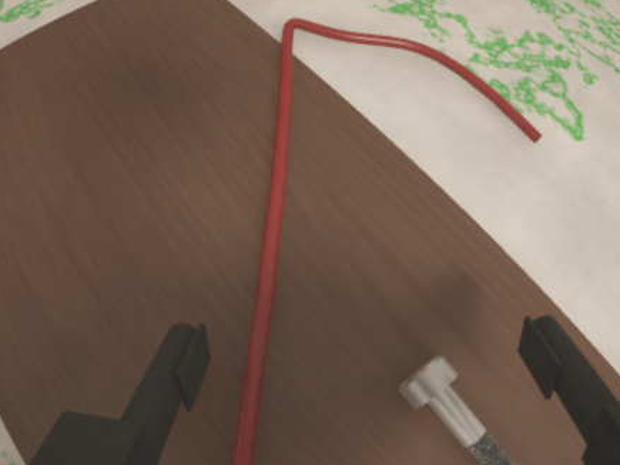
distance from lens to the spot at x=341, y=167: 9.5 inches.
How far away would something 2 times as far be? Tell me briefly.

That would be 19 inches.

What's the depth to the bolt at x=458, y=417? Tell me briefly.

The depth of the bolt at x=458, y=417 is 6.6 inches.

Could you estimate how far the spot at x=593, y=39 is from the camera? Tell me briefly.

The z-distance from the camera to the spot at x=593, y=39 is 14.1 inches.

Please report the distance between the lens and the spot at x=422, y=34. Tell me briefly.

Relative to the camera, the spot at x=422, y=34 sits at a depth of 12.3 inches.

